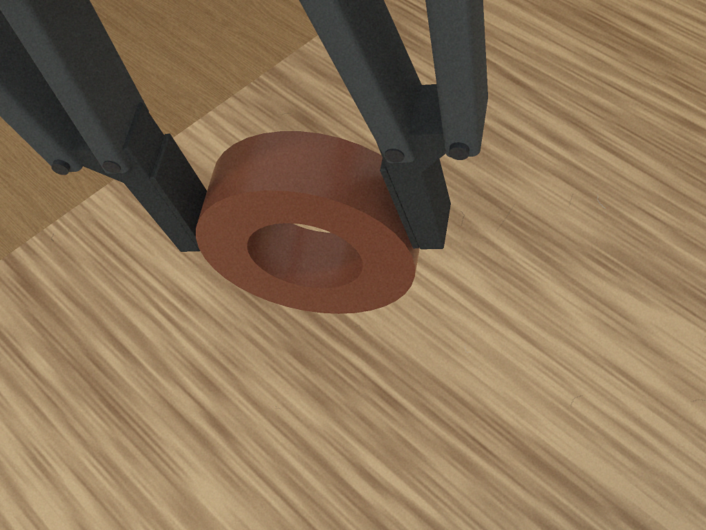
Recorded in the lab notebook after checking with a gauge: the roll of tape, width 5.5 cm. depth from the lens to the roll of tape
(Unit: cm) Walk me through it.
True size ≈ 5.5 cm, as given
Edge pixels: (205, 198), (410, 243)
Size in pixels = √((410 − 205)² + (243 − 198)²) = 210 px
Focal length ≈ 1090 px
Distance = focal length × true size ÷ size in pixels = 1090 × 5.5 ÷ 210 = 28.5 cm
